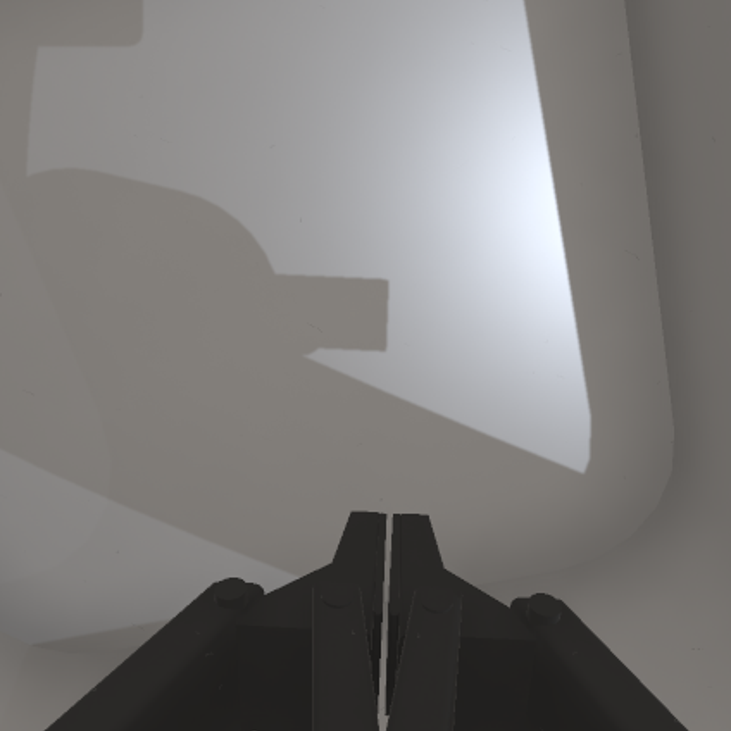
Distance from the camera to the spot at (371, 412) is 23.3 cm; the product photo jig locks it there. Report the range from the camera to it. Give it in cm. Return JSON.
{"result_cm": 23.3}
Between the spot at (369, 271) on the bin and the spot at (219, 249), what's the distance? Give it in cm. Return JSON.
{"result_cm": 5.1}
